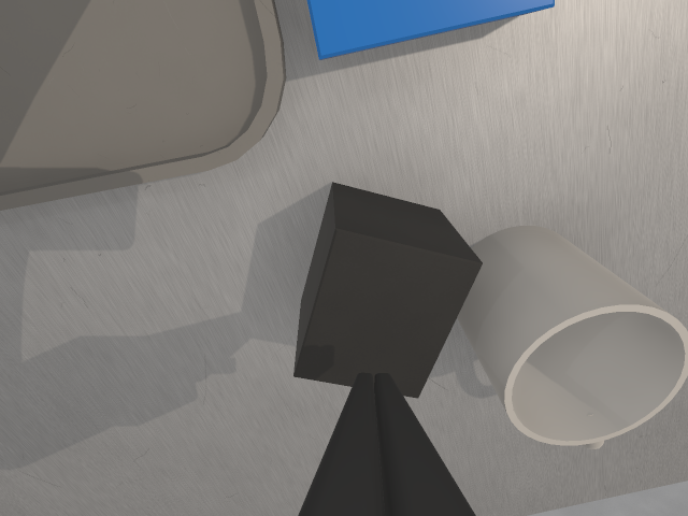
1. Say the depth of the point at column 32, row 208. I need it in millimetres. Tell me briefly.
Looks like 194 mm.
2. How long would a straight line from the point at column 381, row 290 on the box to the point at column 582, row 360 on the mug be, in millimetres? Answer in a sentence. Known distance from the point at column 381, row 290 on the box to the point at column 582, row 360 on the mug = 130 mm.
It comes to 130 mm.
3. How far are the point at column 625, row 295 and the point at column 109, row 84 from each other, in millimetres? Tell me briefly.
Straight line: 228 mm.
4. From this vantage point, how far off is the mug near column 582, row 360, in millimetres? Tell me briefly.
205 mm from the camera.
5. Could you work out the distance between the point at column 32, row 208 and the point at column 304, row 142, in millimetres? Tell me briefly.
Straight line: 141 mm.
